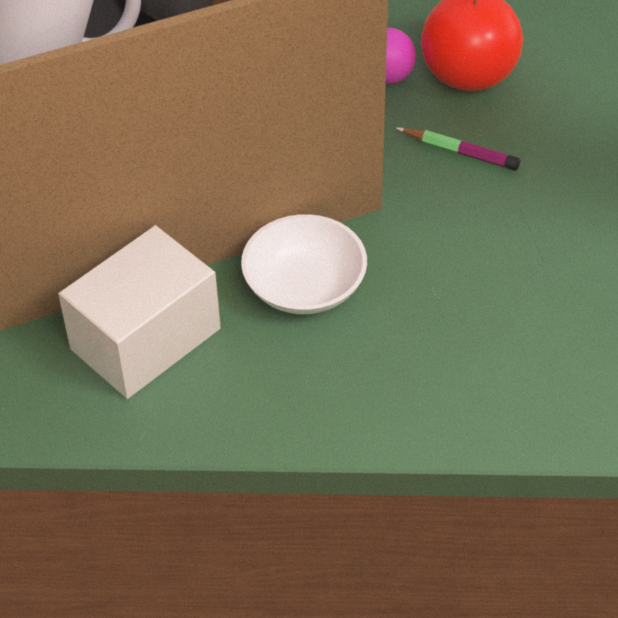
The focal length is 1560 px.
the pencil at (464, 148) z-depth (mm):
1155
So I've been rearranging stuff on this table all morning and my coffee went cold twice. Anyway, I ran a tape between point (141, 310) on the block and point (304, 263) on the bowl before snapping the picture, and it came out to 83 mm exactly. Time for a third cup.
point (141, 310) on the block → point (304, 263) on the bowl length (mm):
83
